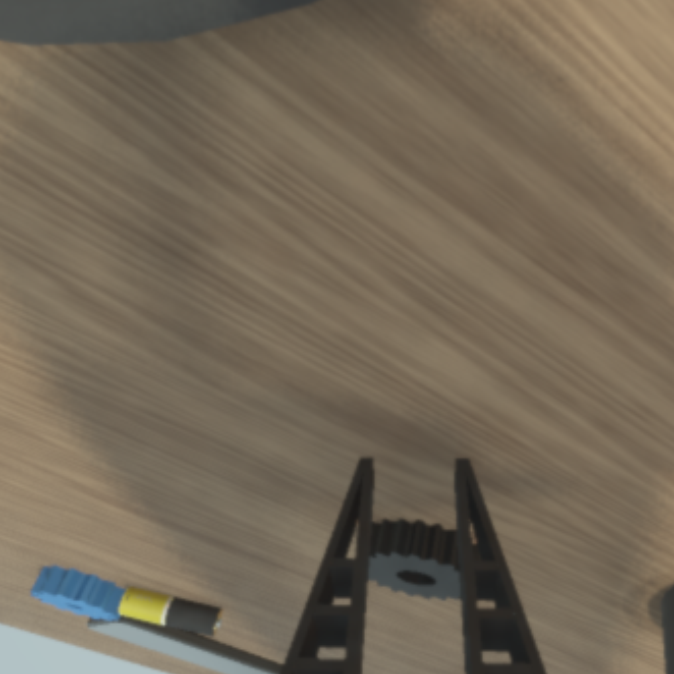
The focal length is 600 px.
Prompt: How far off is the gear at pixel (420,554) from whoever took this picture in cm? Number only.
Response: 16.5

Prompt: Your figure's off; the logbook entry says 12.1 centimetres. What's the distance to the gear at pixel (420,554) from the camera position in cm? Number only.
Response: 12.1

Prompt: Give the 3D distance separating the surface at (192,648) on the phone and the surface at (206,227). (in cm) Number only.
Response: 27.4

